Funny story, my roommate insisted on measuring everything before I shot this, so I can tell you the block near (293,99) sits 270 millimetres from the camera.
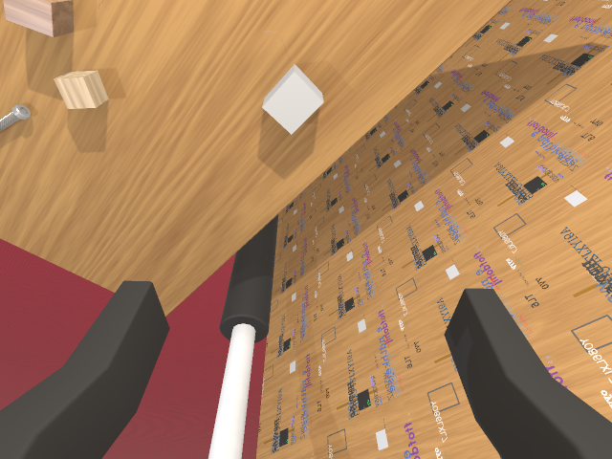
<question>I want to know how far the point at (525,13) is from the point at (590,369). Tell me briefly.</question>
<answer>I get 589 millimetres.</answer>
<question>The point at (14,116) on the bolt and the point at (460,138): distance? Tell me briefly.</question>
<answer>Straight line: 538 millimetres.</answer>
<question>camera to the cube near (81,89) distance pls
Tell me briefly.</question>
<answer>The depth is 266 millimetres.</answer>
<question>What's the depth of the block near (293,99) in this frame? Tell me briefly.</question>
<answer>I'll go with the given 270 millimetres.</answer>
